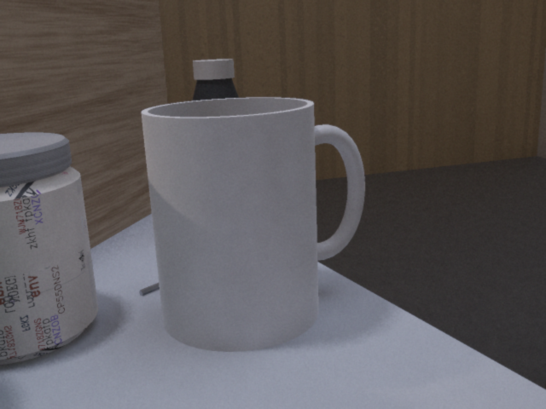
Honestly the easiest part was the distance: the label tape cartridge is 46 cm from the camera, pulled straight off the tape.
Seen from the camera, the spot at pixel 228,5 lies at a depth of 384 cm.
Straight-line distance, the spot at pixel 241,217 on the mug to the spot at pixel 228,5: 382 cm.
